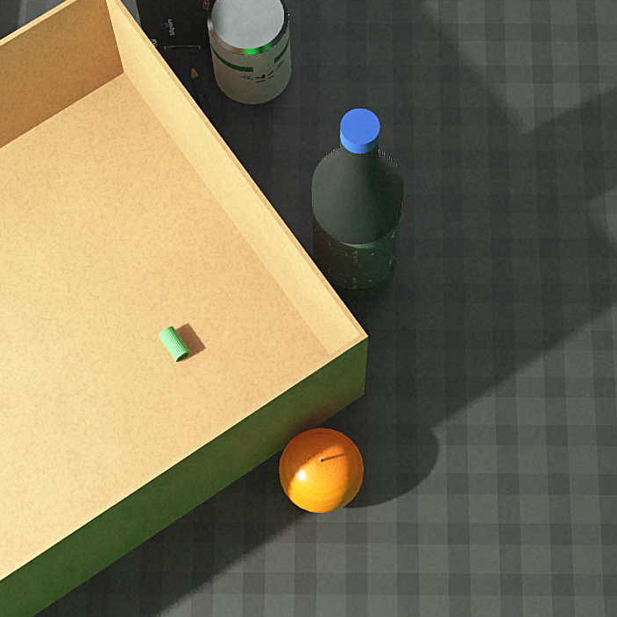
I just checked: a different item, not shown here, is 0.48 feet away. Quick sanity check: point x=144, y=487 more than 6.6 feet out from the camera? No
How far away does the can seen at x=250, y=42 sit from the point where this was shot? About 5 feet from the camera.
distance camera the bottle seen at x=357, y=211 I'd estimate 4.5 feet.
